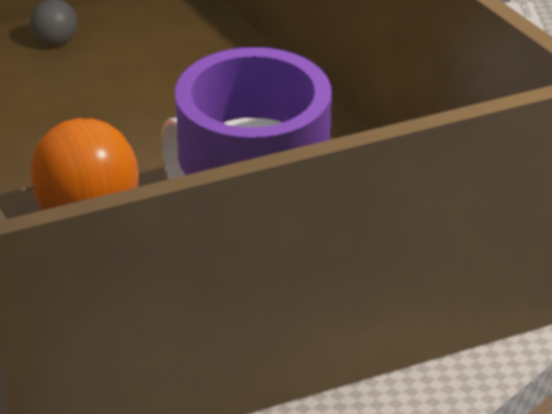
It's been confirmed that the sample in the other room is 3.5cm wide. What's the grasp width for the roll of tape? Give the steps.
Distance from the camera: about 112.5 cm
Edges: (177, 119), (329, 82)
Apparent size = sqrt((329 - 177)^2 + (119 - 82)^2) = 156 px
Focal length: about 1840 px
Real size = distance from the camera * apparent size / focal length = 112.5 * 156 / 1840 = 9.5 cm
